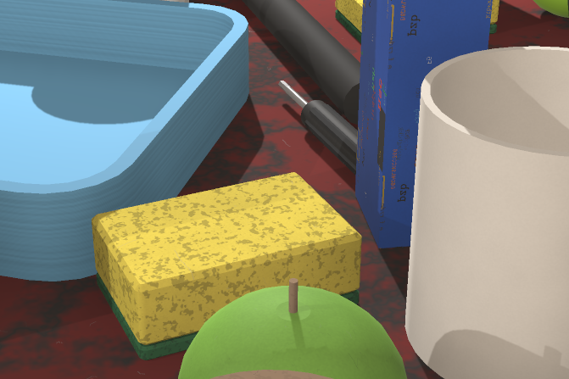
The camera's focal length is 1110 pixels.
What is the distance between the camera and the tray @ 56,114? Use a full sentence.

Seen from the camera, the tray @ 56,114 lies at a depth of 22.7 inches.

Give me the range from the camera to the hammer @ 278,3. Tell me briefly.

The camera depth at the hammer @ 278,3 is 26.2 inches.

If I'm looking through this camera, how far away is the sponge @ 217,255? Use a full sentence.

In camera coordinates, the sponge @ 217,255 has a depth of 15.7 inches.

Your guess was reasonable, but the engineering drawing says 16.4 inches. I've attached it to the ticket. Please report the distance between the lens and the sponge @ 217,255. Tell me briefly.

Measured from the camera, the sponge @ 217,255 is 16.4 inches away.

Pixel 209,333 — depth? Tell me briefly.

The camera depth at pixel 209,333 is 13 inches.

